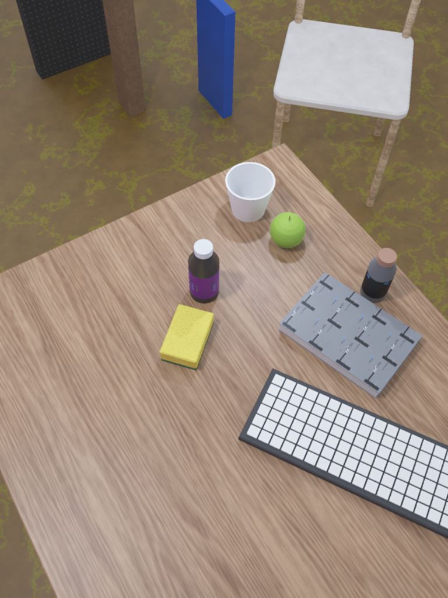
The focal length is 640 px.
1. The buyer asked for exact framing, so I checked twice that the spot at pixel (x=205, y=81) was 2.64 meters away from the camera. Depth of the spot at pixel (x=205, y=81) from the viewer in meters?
2.64 meters
